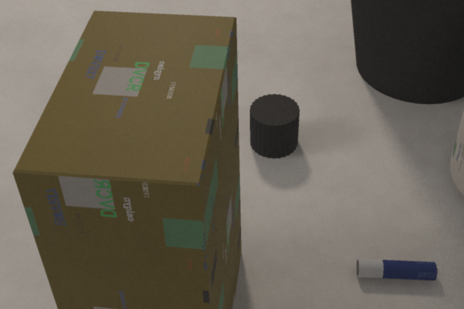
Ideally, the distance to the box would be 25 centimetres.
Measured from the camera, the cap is 45.4 centimetres away.
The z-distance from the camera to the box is 23.5 centimetres.
